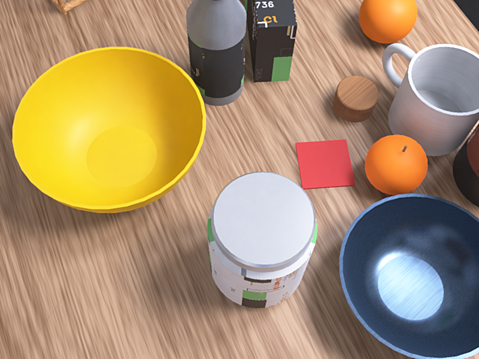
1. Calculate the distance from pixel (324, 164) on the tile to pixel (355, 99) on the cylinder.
0.078 meters
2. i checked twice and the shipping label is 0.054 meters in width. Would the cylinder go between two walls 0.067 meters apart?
yes
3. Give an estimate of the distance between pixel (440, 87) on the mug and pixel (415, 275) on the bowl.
0.219 meters
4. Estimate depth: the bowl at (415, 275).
0.536 meters
